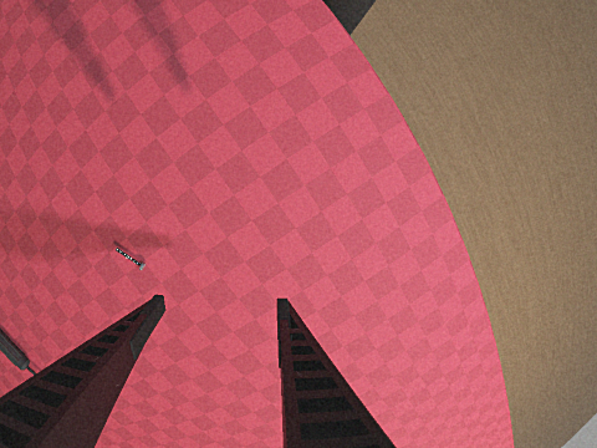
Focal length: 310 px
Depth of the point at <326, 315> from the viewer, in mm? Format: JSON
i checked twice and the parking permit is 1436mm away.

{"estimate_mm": 237}

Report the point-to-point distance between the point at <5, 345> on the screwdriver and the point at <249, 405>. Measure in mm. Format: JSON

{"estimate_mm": 277}

